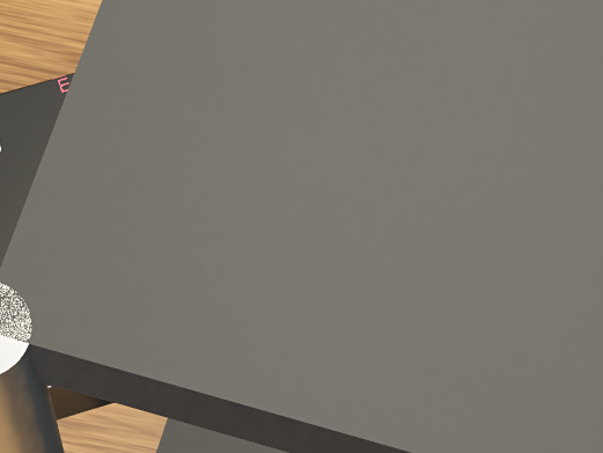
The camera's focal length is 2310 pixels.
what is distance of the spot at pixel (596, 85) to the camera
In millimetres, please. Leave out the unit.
265
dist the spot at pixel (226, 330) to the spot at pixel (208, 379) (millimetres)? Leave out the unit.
6
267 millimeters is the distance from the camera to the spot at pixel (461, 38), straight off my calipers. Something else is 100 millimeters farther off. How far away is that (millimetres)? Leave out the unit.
367
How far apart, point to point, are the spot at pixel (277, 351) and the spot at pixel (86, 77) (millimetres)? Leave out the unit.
40
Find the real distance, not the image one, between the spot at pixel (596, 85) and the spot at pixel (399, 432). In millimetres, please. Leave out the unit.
48
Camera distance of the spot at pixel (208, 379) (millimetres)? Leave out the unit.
249
